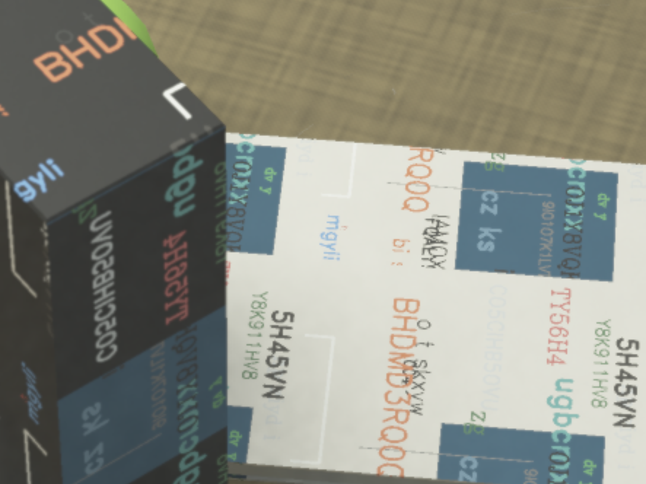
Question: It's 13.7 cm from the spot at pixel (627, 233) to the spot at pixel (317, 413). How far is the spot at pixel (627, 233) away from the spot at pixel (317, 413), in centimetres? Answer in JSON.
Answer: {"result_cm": 13.7}

